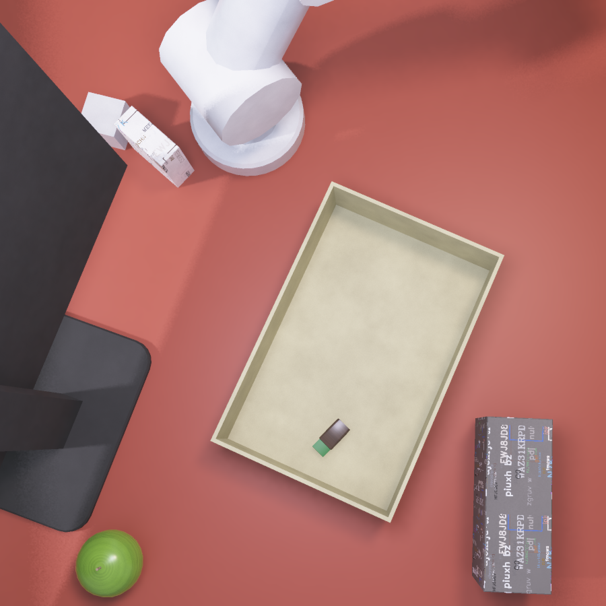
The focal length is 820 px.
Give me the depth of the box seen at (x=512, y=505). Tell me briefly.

Somewhere near 80.7 centimetres.

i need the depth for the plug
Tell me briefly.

Maybe 90 centimetres.

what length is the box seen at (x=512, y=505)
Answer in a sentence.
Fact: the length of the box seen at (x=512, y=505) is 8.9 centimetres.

It's 8.9 centimetres long.

